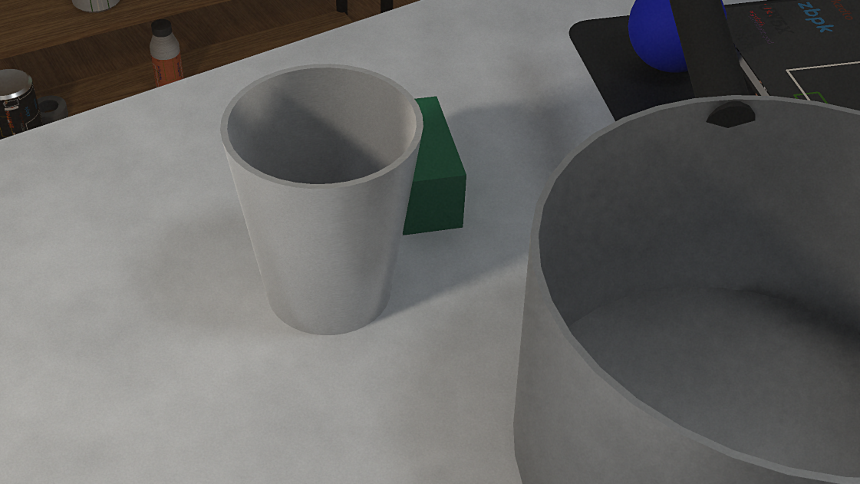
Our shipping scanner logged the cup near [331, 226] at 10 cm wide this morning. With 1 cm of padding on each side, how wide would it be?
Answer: 12 cm
